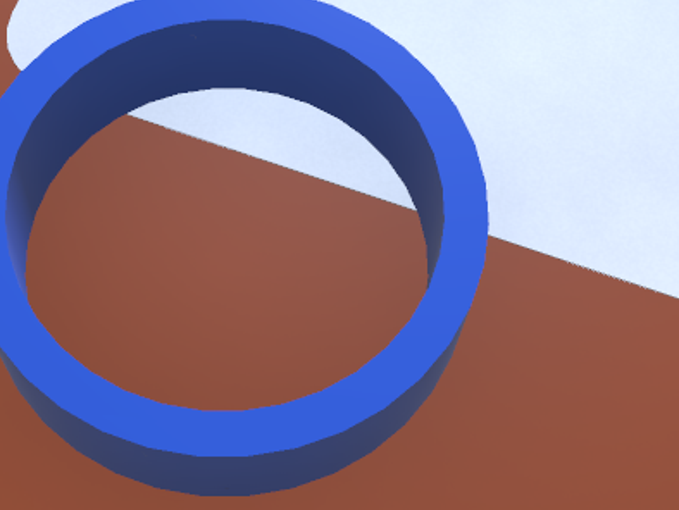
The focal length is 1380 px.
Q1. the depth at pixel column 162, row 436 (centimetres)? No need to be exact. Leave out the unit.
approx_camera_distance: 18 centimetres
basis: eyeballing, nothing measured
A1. 22

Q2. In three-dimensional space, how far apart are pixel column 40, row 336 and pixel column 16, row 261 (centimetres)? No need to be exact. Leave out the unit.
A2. 2

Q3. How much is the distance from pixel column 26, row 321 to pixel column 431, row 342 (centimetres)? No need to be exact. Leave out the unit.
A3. 7

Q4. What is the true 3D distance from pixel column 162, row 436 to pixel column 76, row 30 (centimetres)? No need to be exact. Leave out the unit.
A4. 8

